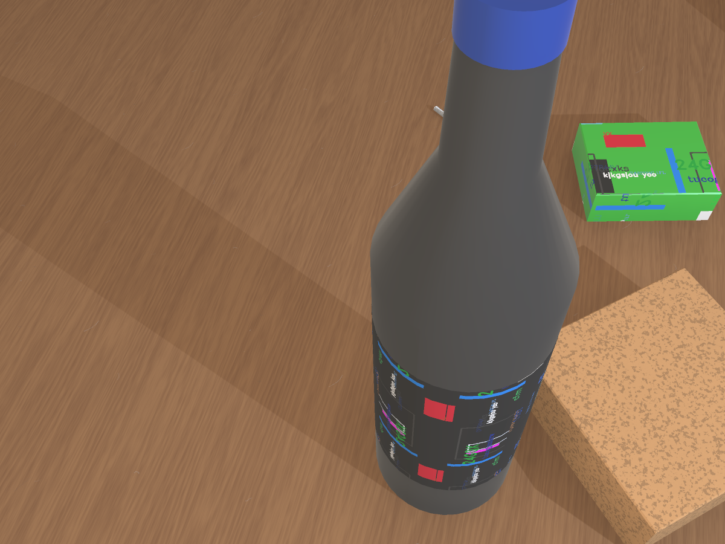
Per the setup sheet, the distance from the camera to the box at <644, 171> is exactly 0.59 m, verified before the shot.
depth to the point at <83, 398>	0.528 m.
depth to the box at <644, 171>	0.59 m.
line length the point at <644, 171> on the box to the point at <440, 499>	0.308 m.
